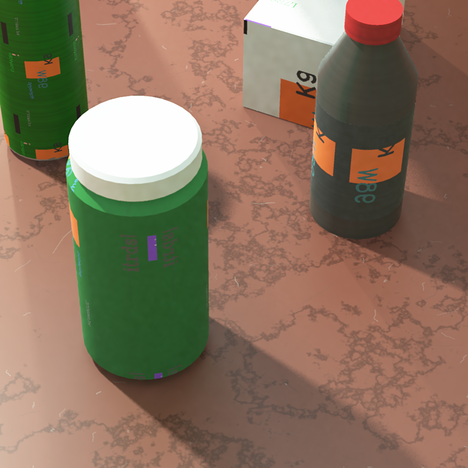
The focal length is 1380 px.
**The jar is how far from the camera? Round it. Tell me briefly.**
Roughly 64 cm from the viewpoint.

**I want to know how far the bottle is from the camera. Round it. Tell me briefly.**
74 cm from the camera.

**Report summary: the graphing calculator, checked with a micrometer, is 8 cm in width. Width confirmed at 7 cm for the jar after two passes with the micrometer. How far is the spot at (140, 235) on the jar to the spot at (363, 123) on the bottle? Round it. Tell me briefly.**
17 cm

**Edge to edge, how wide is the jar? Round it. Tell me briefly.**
7 cm wide.

